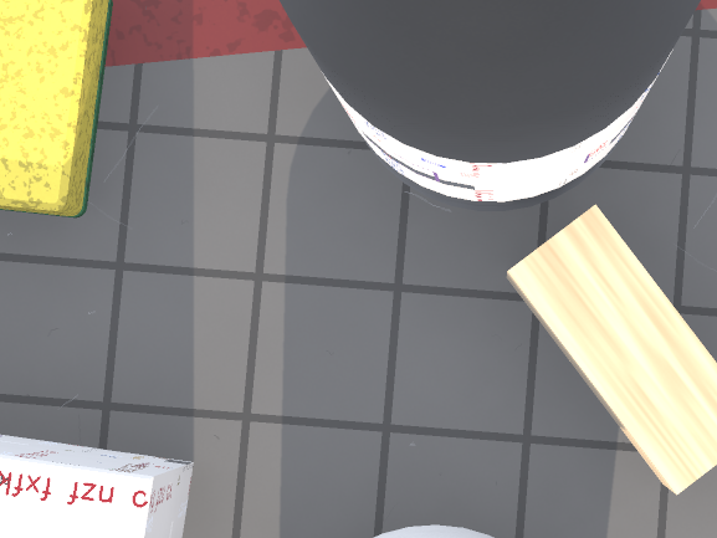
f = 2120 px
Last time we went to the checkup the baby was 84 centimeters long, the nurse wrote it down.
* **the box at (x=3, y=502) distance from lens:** 54.7 centimeters
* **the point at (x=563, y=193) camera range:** 61.3 centimeters
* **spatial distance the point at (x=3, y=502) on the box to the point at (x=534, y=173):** 16.2 centimeters
